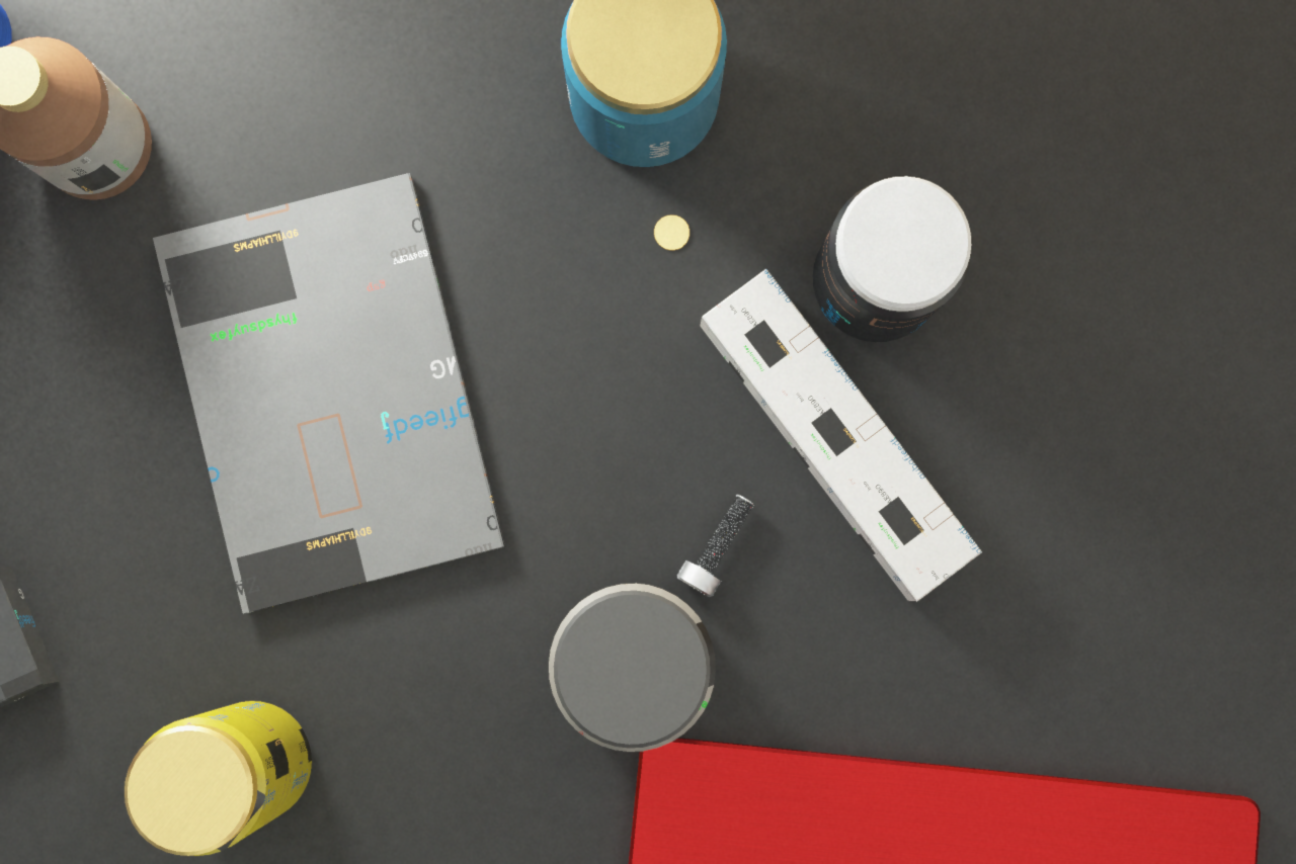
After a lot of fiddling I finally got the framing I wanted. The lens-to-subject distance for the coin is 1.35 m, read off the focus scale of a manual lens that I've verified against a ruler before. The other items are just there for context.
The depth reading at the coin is 1.35 m.
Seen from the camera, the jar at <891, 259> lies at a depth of 1.2 m.
